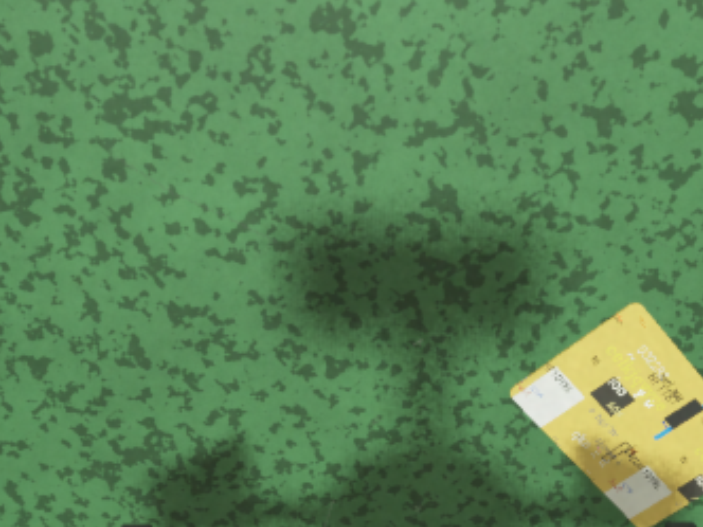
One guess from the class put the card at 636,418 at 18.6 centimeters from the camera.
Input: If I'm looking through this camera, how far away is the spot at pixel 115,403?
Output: 25.3 centimeters
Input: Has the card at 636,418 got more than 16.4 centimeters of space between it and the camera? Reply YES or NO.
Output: YES
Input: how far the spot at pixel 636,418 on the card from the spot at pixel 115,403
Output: 18.4 centimeters
